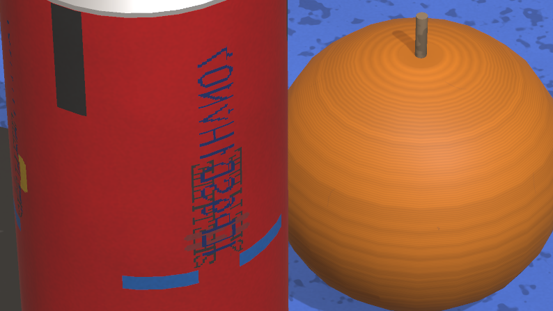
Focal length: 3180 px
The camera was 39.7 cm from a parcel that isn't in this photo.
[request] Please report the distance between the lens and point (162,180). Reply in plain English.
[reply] The camera sees point (162,180) at a depth of 58 cm.
